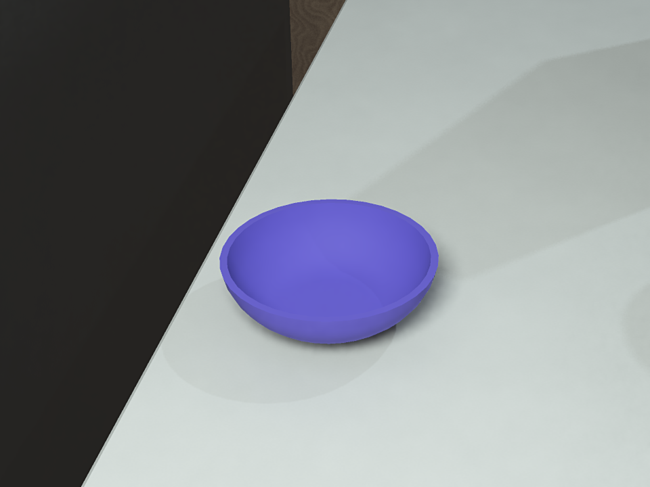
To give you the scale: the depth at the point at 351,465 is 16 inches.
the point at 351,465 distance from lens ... 16 inches
